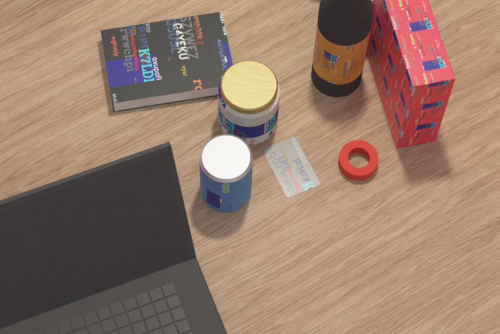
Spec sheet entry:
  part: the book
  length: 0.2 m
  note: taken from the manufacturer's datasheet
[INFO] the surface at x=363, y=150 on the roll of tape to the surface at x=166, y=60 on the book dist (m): 0.3
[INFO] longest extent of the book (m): 0.2
